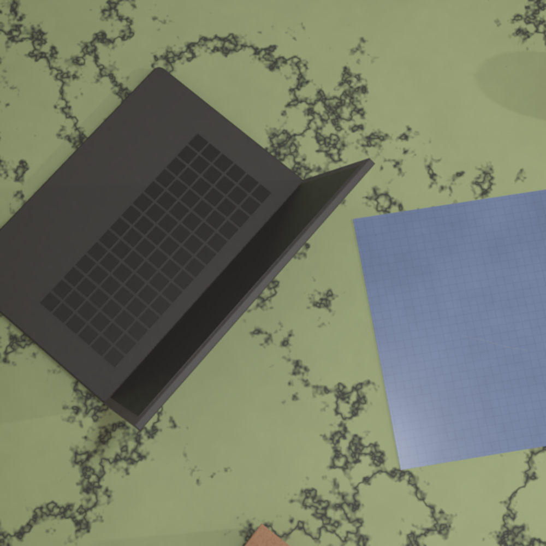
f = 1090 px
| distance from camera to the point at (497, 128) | 49.9 inches |
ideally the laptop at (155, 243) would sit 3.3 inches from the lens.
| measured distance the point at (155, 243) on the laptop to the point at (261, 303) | 5.3 inches |
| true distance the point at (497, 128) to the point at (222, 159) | 12.7 inches |
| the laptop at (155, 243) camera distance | 47.8 inches |
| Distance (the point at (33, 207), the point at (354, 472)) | 18.2 inches |
